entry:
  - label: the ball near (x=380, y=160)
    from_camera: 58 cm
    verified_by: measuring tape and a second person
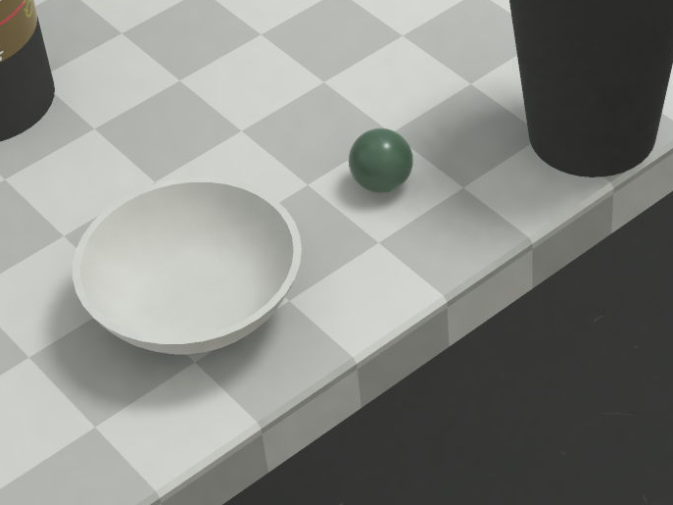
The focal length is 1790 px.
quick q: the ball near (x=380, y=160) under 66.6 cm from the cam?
Yes.
